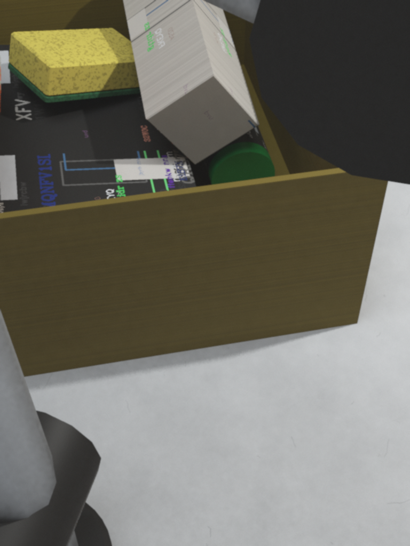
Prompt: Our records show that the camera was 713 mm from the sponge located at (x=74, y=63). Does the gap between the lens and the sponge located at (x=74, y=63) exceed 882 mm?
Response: No.

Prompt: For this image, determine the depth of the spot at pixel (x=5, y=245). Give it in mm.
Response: 532 mm.

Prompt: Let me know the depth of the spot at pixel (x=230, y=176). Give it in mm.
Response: 745 mm.

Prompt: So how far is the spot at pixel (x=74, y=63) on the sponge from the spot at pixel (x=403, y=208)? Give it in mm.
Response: 335 mm.

